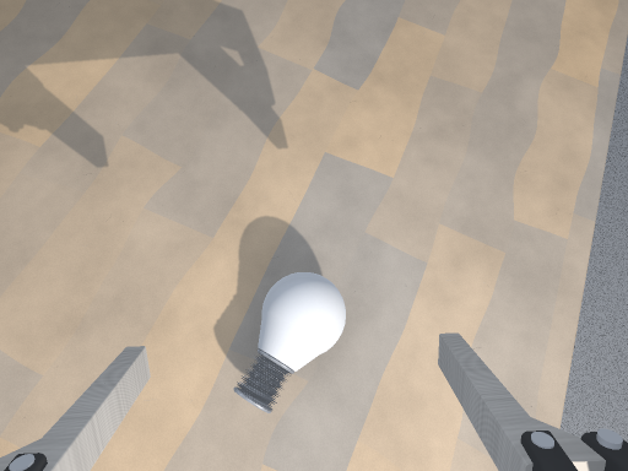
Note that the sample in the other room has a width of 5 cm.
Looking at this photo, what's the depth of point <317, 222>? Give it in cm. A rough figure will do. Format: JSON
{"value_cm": 28}
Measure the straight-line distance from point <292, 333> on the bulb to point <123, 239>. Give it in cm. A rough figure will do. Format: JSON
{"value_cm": 14}
